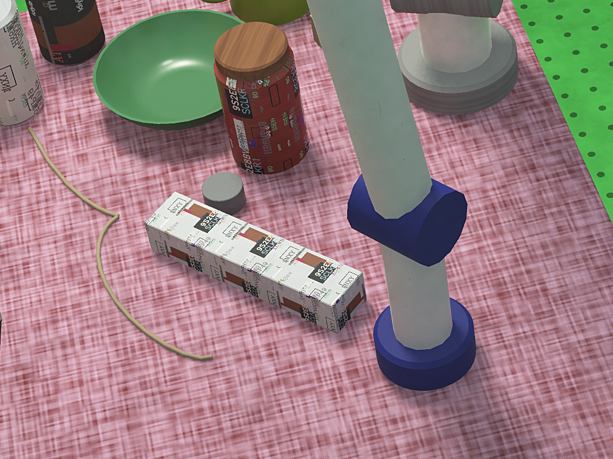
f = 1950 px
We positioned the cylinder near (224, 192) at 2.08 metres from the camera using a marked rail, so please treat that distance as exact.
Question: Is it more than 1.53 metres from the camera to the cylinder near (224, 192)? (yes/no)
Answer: yes

